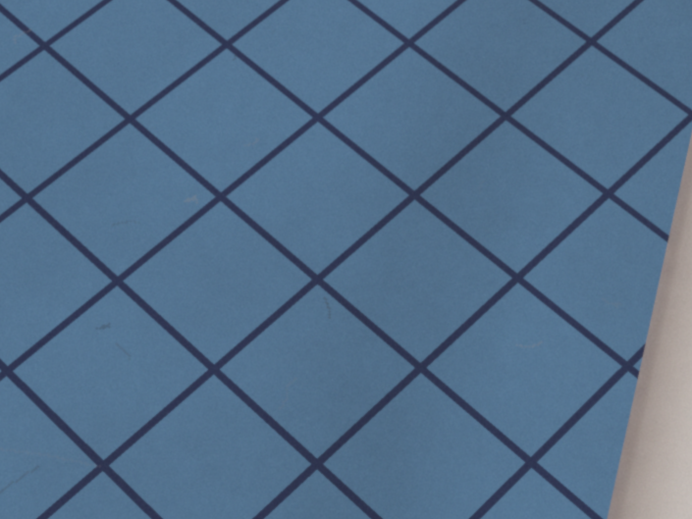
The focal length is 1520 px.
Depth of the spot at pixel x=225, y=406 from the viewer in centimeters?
34.2 centimeters

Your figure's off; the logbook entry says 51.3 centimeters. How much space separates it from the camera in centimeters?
51.3 centimeters

